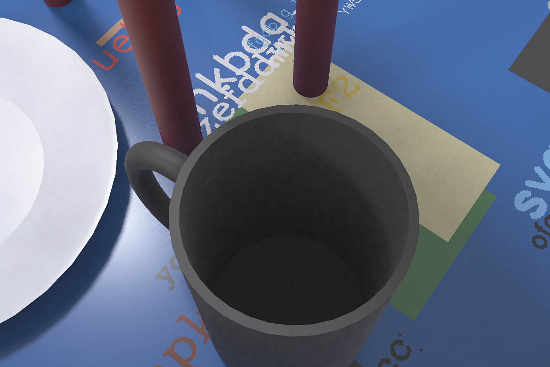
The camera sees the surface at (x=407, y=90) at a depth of 34.3 cm.
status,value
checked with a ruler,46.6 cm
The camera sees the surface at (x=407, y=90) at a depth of 46.6 cm.
